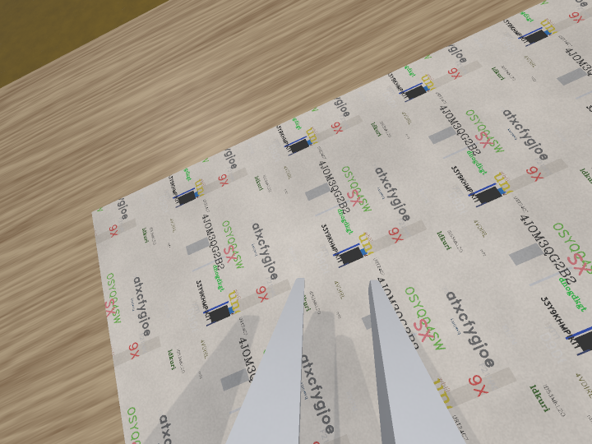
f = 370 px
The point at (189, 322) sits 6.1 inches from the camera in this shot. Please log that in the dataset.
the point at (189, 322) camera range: 6.1 inches.
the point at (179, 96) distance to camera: 8.1 inches.
